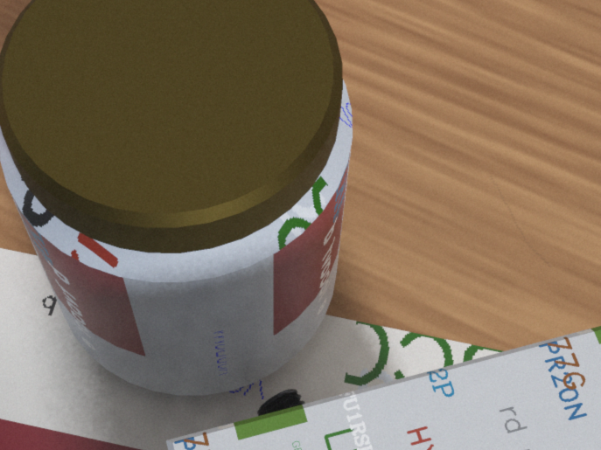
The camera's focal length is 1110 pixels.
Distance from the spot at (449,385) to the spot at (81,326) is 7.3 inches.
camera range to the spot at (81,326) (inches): 14
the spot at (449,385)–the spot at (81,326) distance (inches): 7.3
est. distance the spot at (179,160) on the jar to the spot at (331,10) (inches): 7.9
